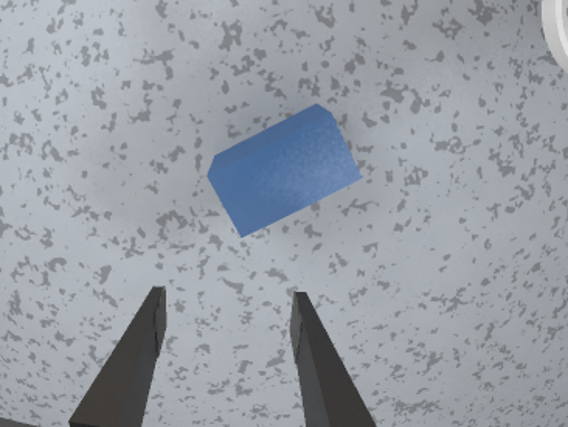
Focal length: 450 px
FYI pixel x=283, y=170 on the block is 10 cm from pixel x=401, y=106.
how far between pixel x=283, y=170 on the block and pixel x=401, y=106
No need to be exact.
10 cm
